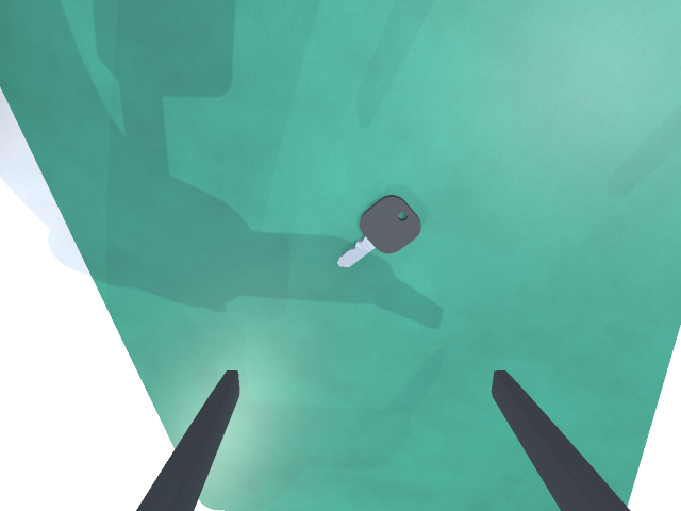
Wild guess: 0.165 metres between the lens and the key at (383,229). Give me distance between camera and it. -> 0.164 metres
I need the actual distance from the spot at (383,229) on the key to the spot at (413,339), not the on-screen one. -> 0.062 metres
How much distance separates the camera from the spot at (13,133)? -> 0.171 metres
